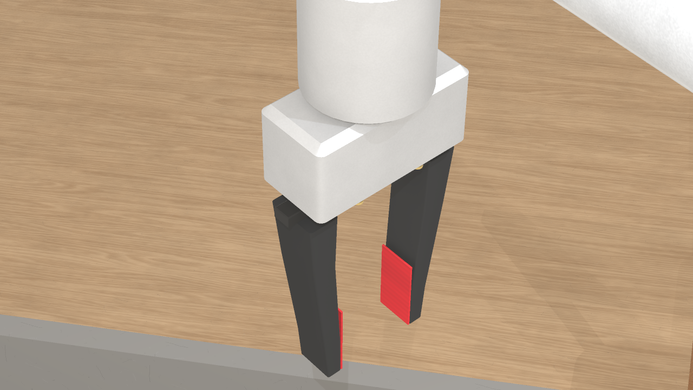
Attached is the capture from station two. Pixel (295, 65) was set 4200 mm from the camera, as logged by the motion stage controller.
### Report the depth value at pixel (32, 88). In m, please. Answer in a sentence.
That's 4.195 metres.

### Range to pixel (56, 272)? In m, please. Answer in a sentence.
That's 3.621 metres.

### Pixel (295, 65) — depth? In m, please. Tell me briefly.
Using the given value, 4.2 metres.

